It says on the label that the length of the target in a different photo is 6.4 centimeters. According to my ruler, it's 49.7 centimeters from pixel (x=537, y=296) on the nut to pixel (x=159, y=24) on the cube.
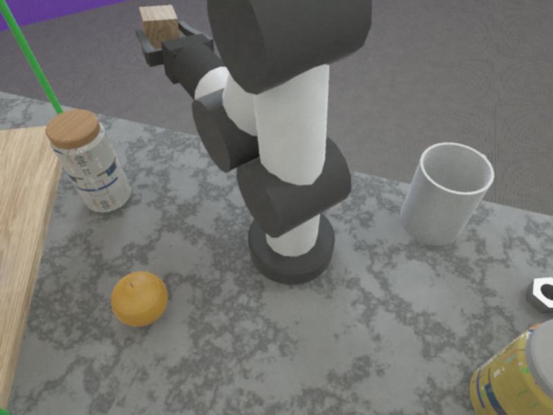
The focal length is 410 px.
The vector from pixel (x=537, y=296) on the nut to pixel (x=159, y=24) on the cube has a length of 49.7 centimeters.
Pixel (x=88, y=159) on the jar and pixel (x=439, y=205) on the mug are 35.6 centimeters apart.
